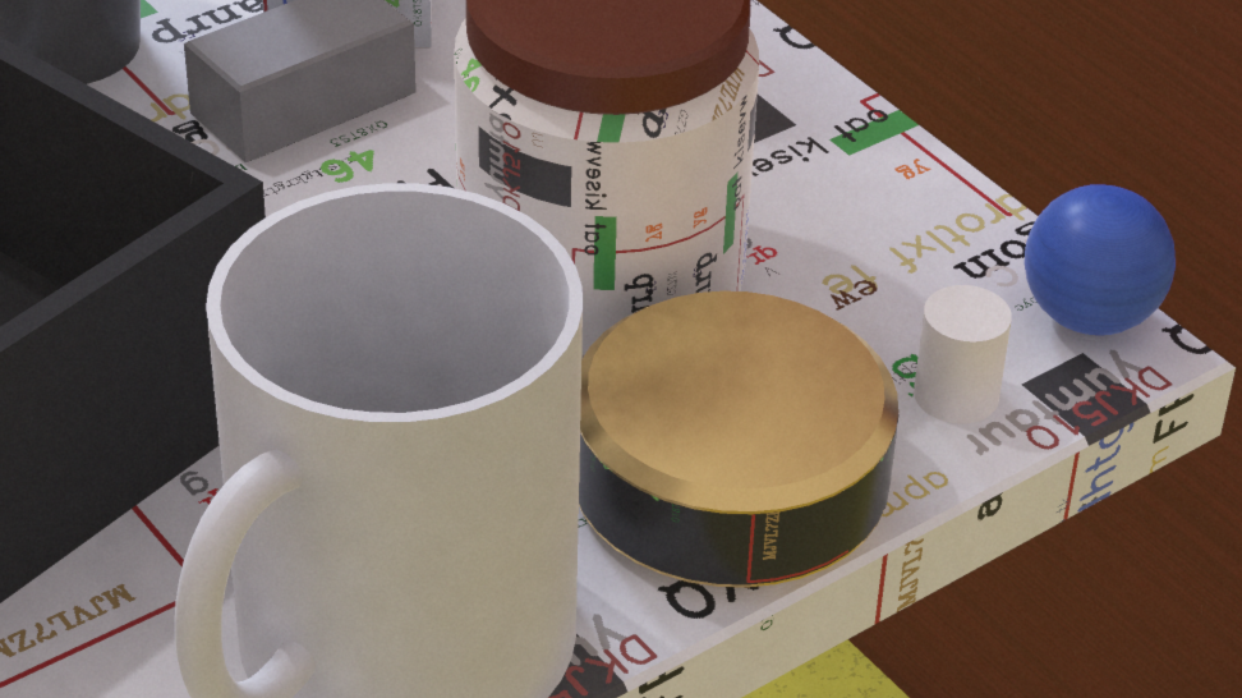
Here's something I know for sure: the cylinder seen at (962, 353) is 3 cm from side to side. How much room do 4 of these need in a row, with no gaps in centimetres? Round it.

12

